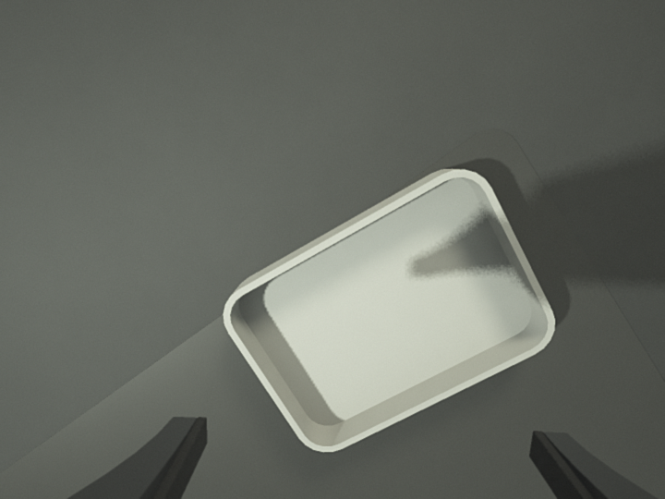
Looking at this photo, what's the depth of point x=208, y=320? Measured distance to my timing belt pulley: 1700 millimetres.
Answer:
I'd estimate 182 millimetres.
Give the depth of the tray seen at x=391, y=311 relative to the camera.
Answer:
It's roughly 176 millimetres from the lens.
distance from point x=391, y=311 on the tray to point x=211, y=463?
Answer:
117 millimetres or so.
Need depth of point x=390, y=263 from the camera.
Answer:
Estimated at 171 millimetres.
